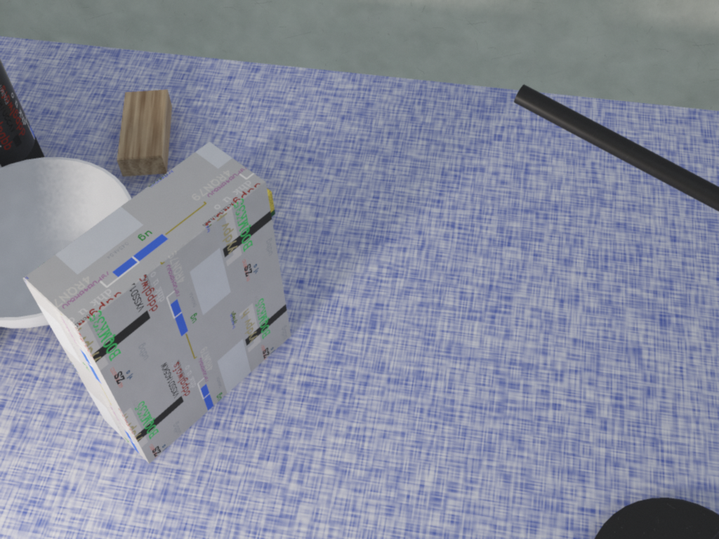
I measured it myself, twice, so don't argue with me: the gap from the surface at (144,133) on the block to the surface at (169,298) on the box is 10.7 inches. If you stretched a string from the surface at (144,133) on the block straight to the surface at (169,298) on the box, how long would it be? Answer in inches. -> 10.7
